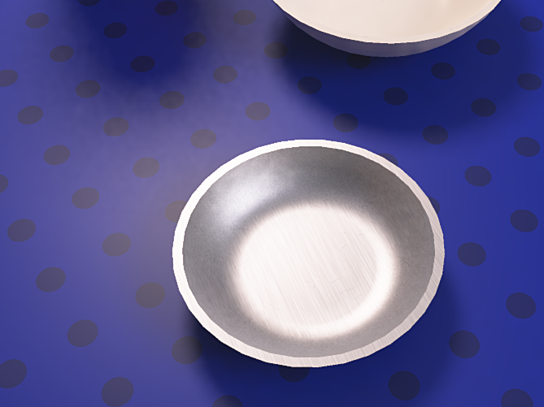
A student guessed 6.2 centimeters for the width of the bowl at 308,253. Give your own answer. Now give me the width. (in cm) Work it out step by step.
Distance ≈ 26.6 cm
Edges: (172, 253), (444, 253)
Apparent size = 444 - 172 = 272 px
Focal length ≈ 840 px
True size = distance · apparent size / focal length = 26.6 · 272 / 840 = 8.6 cm
